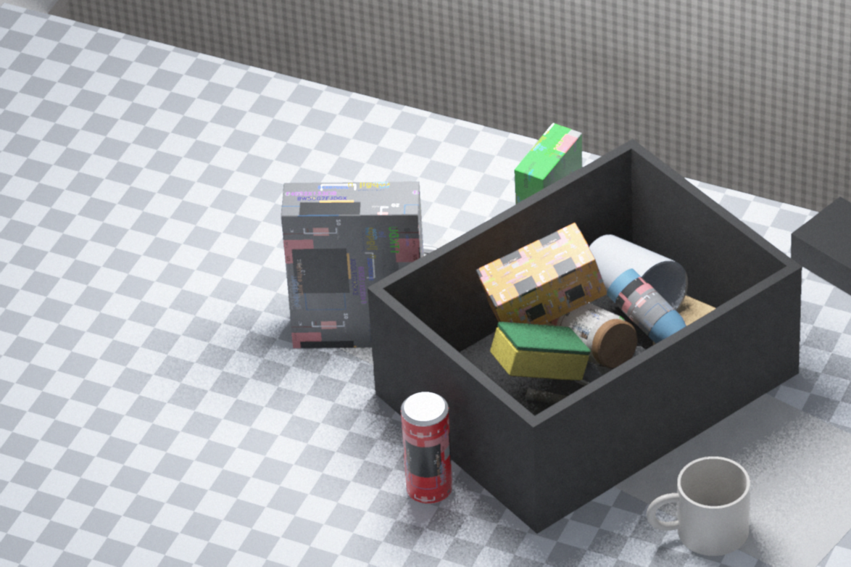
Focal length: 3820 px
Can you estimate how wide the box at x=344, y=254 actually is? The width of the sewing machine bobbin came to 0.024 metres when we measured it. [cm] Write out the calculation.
Distance ≈ 446.5 cm
Opposite edges: (285, 265), (408, 264)
Size in the image = √((408 − 285)² + (265 − 264)²) = 123 px
Physical size = distance × size in the image / focal length = 446.5 × 123 / 3820 = 14.4 cm
